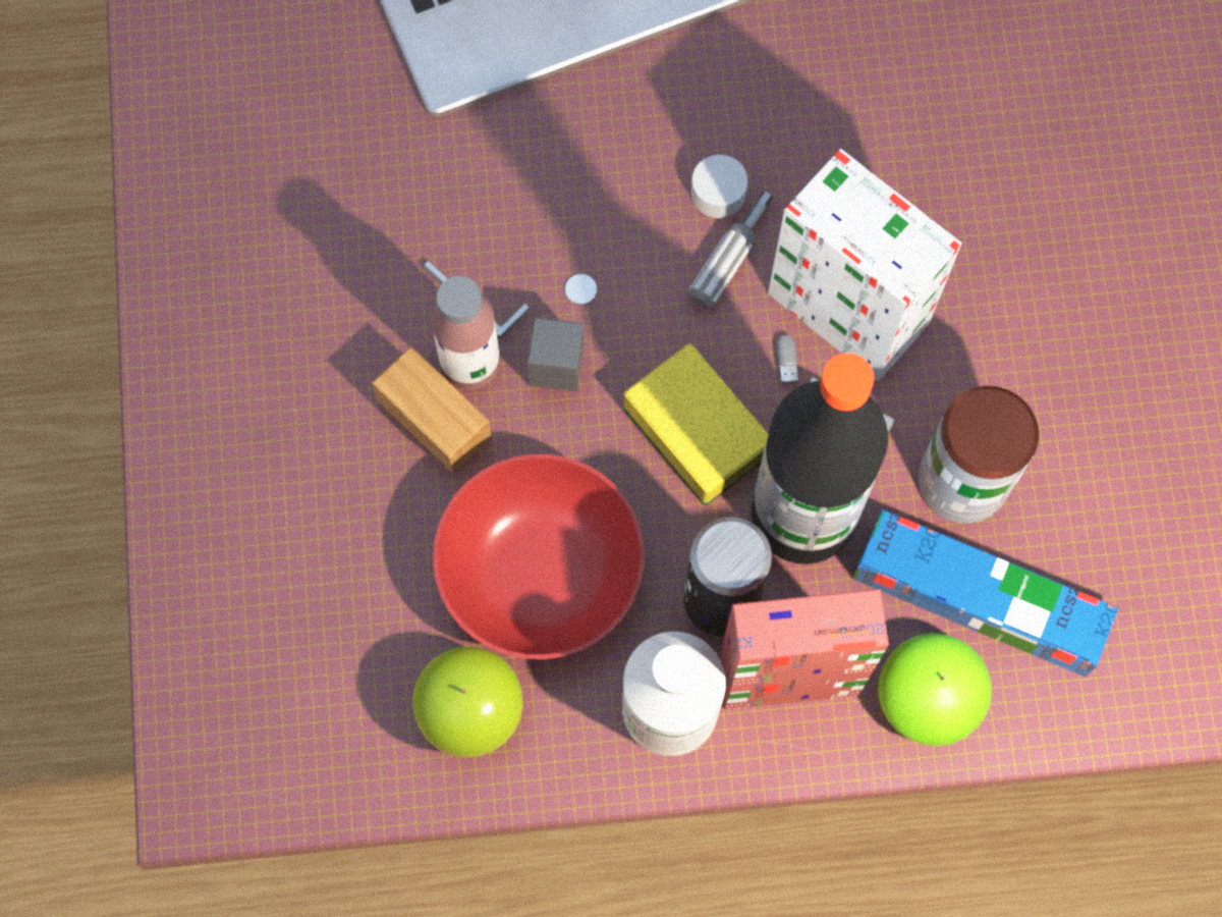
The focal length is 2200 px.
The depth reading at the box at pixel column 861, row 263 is 1.47 m.
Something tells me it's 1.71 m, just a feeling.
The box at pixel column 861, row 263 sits 1.47 m from the camera.
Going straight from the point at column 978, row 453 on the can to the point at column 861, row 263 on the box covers 0.15 m.
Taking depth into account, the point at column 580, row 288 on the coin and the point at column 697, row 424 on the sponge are 0.15 m apart.
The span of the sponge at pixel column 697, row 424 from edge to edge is 0.07 m.
